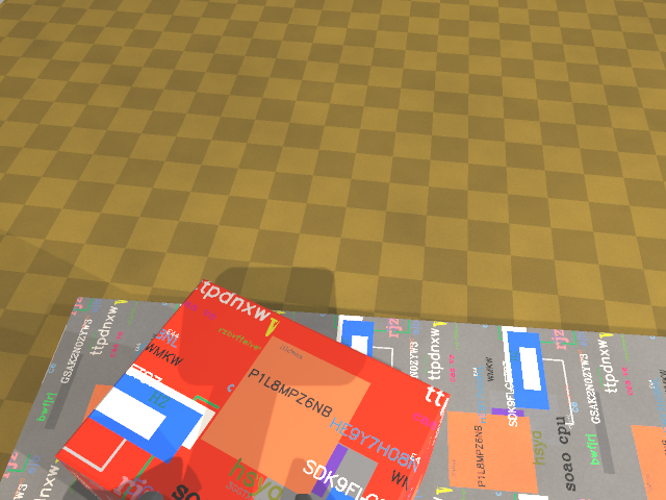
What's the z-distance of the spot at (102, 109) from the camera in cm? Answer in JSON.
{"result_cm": 31.5}
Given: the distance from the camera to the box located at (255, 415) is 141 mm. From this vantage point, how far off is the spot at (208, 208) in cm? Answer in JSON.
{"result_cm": 27.1}
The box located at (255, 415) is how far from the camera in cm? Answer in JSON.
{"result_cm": 14.1}
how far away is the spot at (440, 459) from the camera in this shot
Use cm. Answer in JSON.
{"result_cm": 18.9}
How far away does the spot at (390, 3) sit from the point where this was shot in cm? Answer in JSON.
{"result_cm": 37.7}
